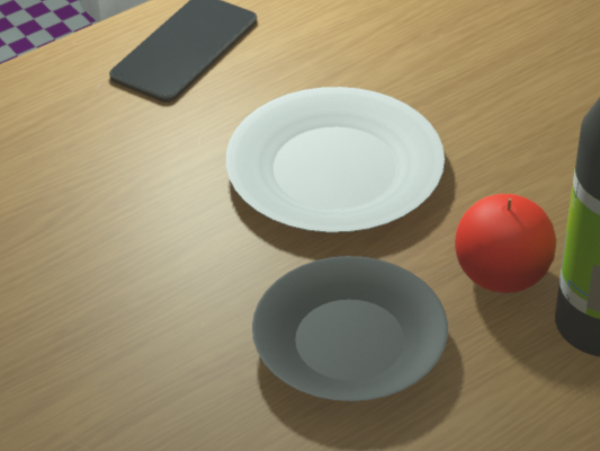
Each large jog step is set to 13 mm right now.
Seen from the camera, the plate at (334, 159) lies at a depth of 1330 mm.
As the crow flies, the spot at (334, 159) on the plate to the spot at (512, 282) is 219 mm.
